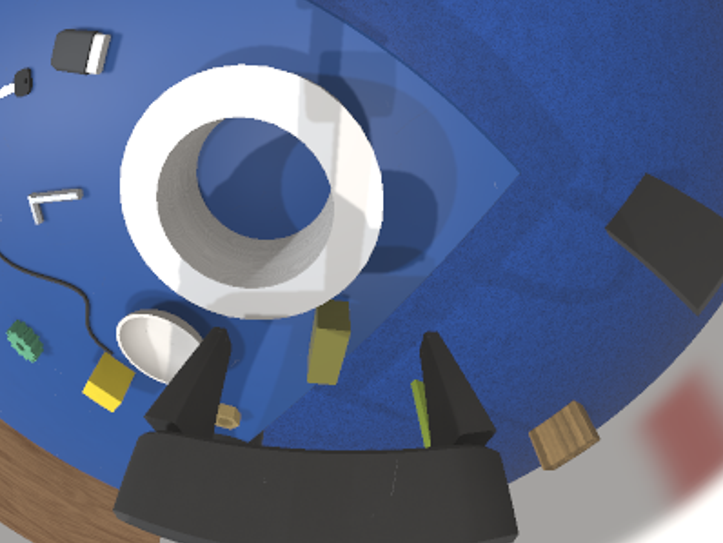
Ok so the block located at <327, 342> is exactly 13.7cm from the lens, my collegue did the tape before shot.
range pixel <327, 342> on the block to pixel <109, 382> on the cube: 15.5cm
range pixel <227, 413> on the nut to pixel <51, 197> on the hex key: 17.4cm
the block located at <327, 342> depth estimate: 13.7cm
